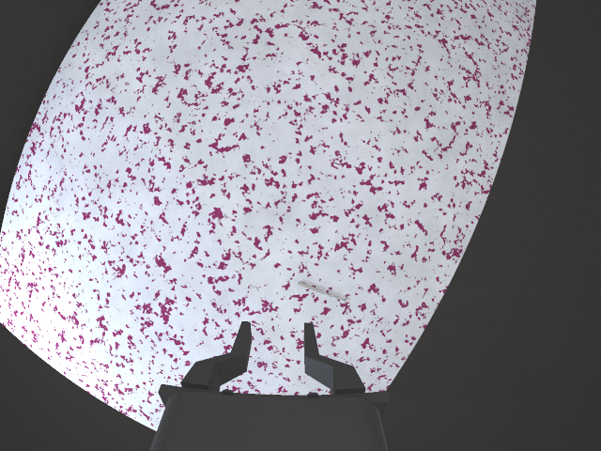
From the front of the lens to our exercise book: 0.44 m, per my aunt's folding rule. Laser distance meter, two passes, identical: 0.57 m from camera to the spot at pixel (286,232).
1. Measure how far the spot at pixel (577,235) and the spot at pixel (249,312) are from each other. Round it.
2.45 m.
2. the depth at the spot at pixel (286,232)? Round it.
0.57 m.
